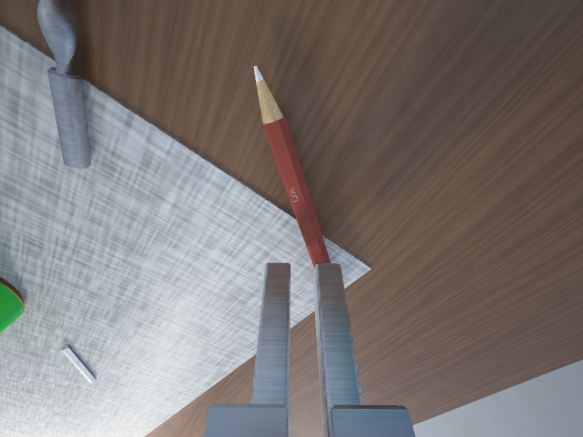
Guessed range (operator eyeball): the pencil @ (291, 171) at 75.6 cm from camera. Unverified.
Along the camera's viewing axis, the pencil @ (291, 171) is 9.5 cm out.
